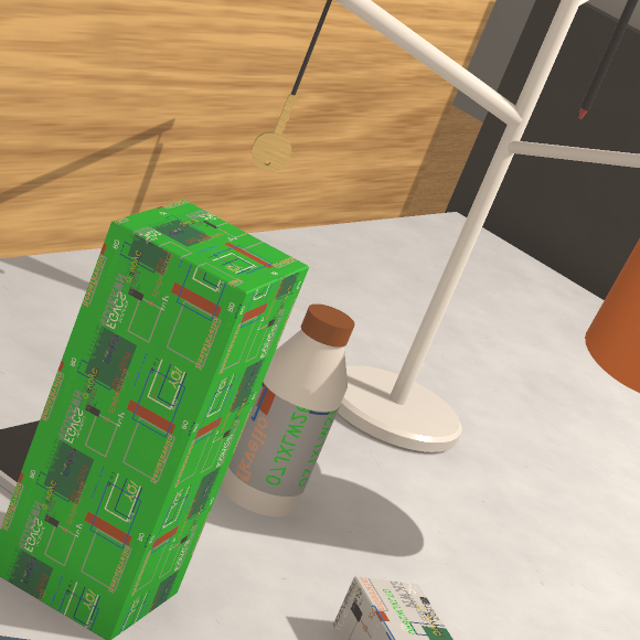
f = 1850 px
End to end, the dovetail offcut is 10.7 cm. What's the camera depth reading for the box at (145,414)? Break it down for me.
True size ≈ 21.8 cm
Endpoints: (60, 613), (220, 219)
Size in the image = √((220 - 60)² + (613 - 219)²) = 425 px
Distance from the camera = focal length · true size / size in the image = 1850 · 21.8 / 425 = 94.9 cm
